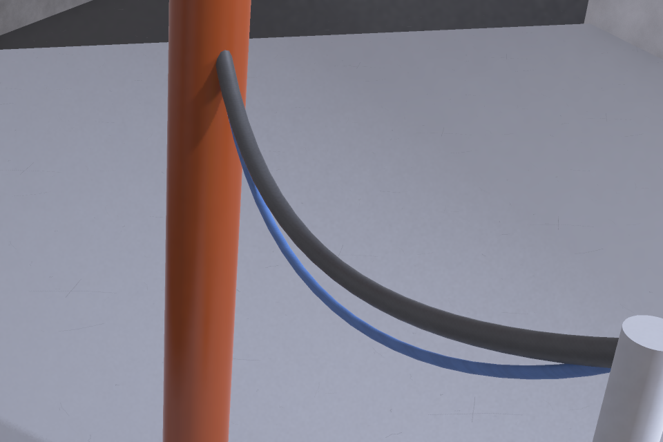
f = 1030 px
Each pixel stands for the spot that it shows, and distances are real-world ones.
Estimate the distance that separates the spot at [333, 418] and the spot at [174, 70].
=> about 10.3 inches
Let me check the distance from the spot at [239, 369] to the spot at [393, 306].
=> about 13 inches
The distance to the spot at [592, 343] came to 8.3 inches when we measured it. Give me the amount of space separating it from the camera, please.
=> 8.3 inches
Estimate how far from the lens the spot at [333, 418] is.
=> about 22.1 inches
